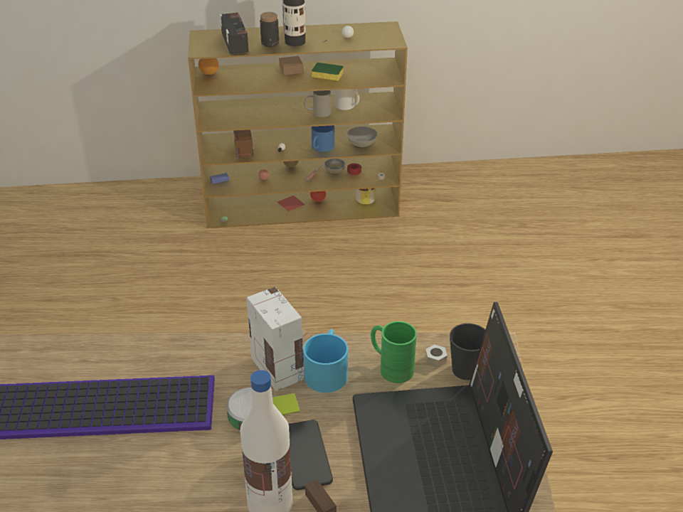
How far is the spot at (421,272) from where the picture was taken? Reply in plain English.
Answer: The depth at the spot at (421,272) is 348 cm.
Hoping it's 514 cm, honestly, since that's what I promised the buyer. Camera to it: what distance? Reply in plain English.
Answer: Measured from the camera, the spot at (421,272) is 348 cm away.
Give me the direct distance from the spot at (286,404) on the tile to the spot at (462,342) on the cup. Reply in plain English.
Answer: A straight line from the spot at (286,404) on the tile to the spot at (462,342) on the cup would be 36 cm long.
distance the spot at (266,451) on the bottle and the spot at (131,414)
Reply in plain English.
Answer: Going straight from the spot at (266,451) on the bottle to the spot at (131,414) covers 38 cm.
